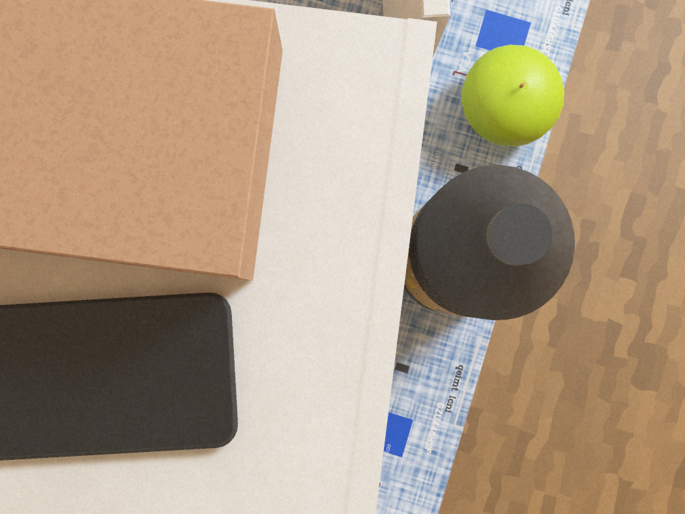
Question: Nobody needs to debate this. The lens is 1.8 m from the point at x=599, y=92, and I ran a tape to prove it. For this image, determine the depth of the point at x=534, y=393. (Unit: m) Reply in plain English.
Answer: It's 1.78 m away.

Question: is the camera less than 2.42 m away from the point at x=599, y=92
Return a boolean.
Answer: True

